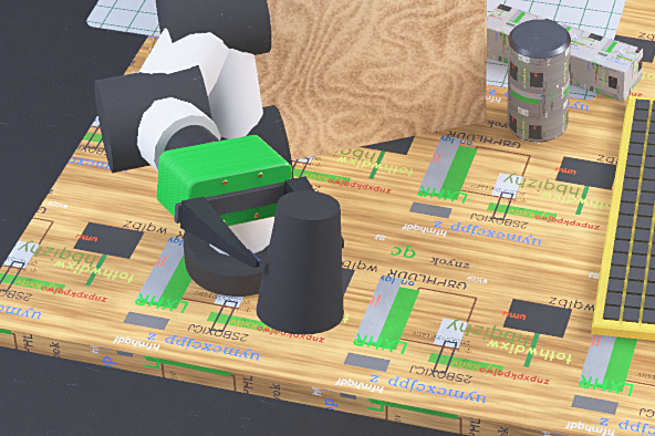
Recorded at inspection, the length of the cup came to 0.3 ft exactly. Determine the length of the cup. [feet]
0.3 ft.
